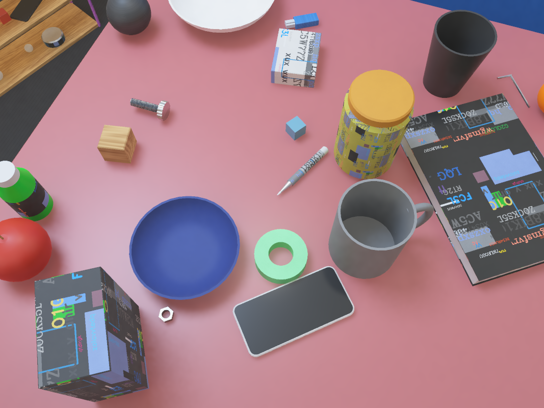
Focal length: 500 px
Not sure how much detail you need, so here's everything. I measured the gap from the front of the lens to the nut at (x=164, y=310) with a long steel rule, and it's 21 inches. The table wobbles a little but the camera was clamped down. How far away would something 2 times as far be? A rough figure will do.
42 inches

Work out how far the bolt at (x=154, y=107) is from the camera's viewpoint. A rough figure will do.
25 inches

